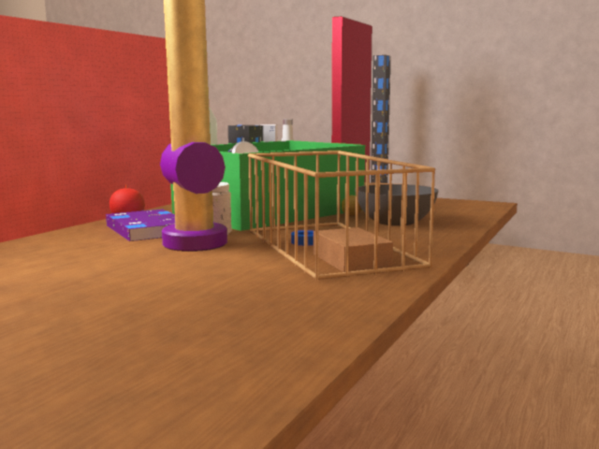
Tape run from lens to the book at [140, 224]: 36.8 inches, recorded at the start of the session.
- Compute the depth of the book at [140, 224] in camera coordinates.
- 36.8 inches
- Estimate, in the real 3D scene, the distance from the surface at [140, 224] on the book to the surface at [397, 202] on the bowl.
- 15.7 inches
